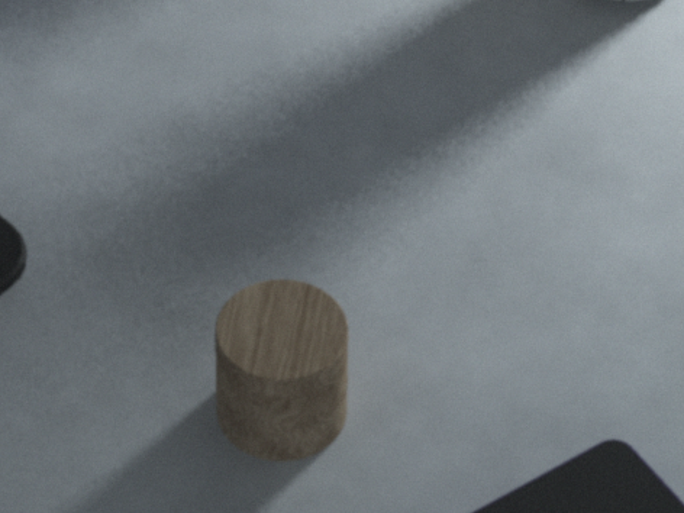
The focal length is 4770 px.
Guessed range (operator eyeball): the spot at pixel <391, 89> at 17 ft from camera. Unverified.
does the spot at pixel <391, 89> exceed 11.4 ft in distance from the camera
No.
